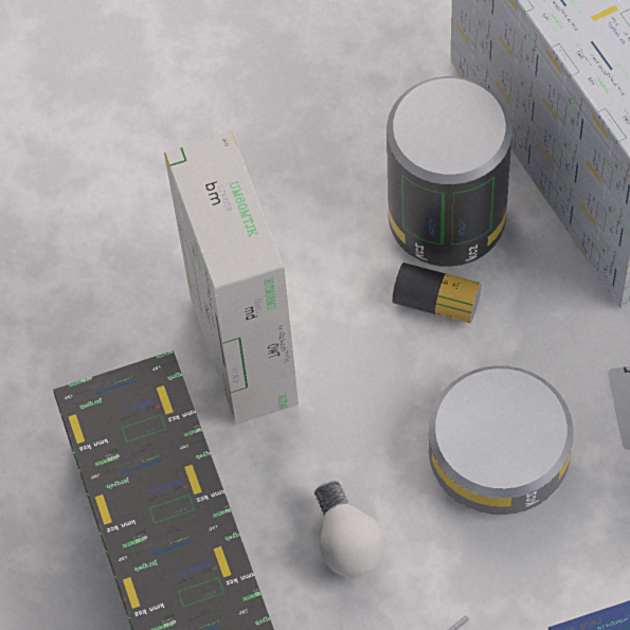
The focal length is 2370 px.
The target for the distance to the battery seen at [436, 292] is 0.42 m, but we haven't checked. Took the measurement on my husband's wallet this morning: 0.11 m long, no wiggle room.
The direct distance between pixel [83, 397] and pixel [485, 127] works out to 0.28 m.
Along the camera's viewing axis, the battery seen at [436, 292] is 1.44 m out.
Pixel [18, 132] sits 1.53 m from the camera.
